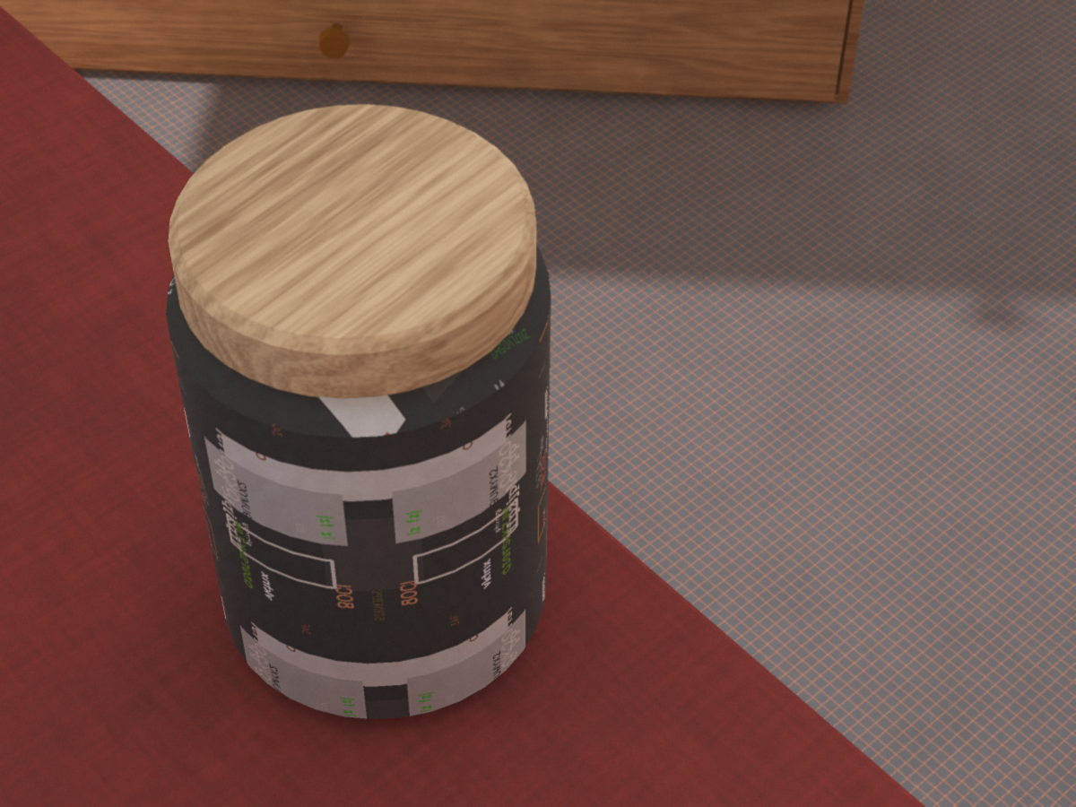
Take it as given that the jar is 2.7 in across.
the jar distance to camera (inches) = 12.8
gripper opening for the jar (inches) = 2.7
